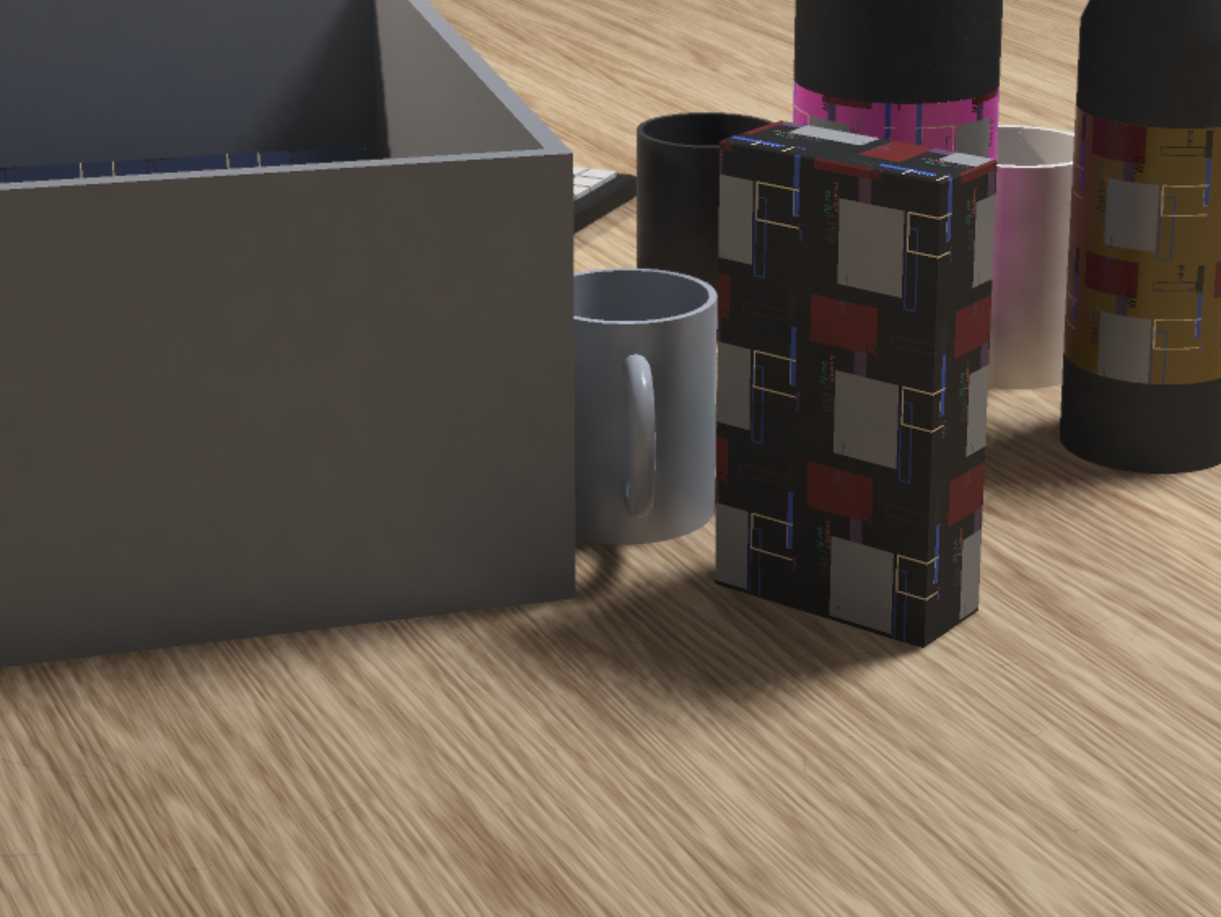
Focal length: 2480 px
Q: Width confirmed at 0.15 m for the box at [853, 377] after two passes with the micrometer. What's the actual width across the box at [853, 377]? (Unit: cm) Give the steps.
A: True size = 15.0 cm (from the question)
So the width is 15.0 cm.
